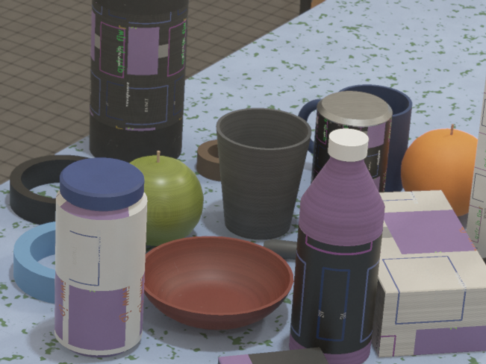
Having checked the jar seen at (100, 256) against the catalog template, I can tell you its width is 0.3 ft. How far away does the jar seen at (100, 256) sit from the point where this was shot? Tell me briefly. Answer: Depth: 6.6 ft.
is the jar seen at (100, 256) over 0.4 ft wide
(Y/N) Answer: N.
